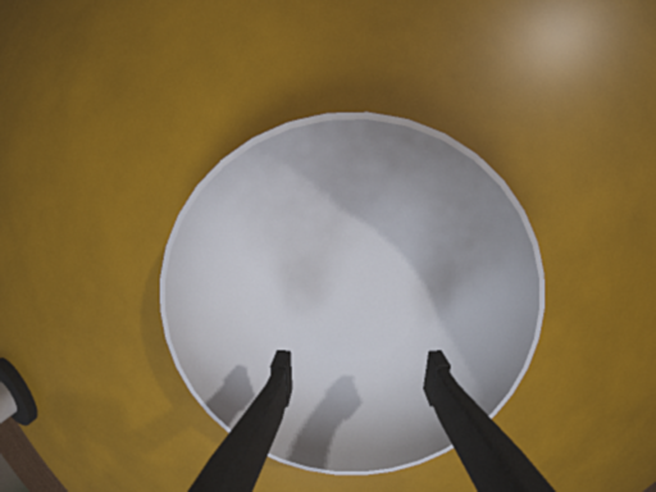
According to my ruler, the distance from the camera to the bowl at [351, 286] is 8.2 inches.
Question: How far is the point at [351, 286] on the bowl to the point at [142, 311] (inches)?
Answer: 6.7 inches

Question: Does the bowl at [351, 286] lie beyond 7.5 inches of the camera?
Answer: yes

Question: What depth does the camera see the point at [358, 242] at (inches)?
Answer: 8 inches

